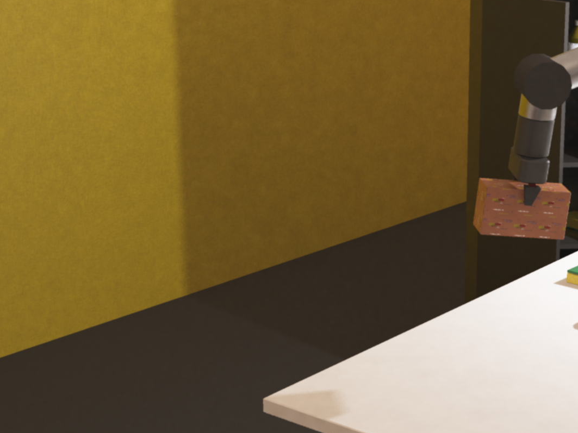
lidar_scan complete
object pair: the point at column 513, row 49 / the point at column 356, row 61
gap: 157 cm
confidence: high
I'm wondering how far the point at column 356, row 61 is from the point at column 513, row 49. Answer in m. 1.57 metres
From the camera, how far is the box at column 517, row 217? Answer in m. 2.11 metres
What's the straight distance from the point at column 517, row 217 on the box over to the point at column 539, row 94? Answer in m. 0.2 metres
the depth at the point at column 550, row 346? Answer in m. 2.18 metres
